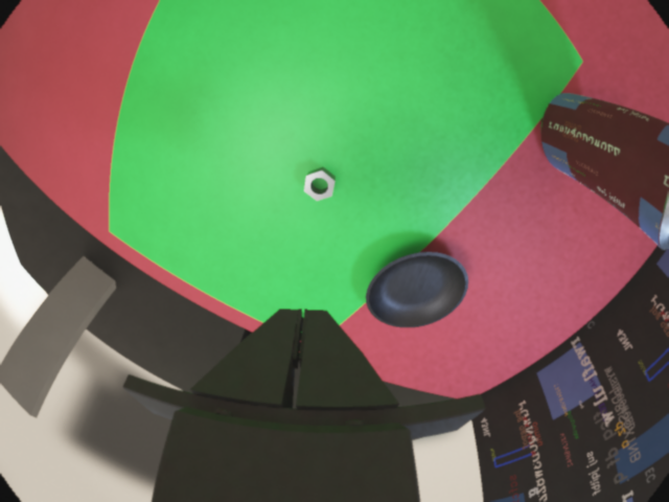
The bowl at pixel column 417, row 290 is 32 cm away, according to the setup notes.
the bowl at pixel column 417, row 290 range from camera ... 32 cm
